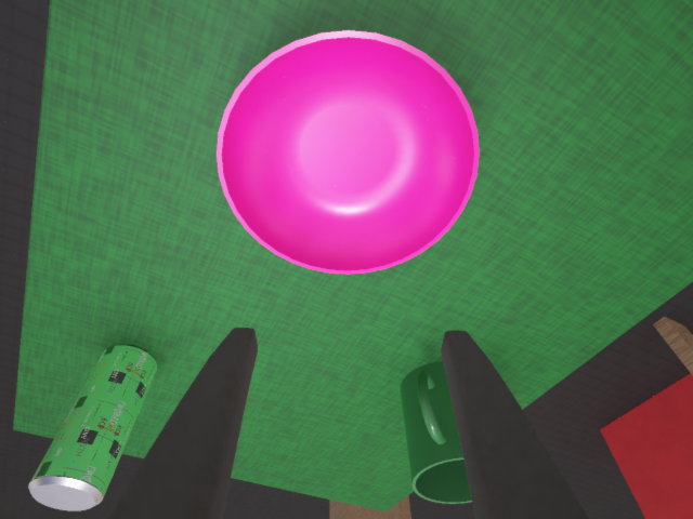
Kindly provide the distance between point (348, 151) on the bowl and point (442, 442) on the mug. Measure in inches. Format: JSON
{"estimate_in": 10}
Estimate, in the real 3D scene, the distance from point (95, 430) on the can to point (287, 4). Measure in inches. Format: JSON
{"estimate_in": 14}
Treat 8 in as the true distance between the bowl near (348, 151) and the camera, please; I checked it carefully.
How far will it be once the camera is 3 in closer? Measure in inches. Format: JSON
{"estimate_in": 5}
